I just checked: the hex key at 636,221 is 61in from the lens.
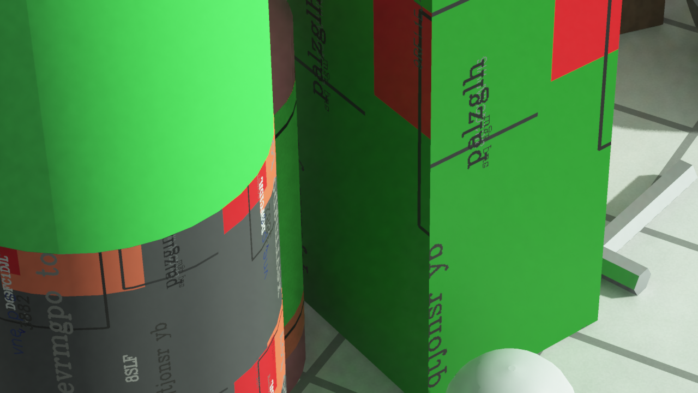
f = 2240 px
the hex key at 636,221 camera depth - 61in
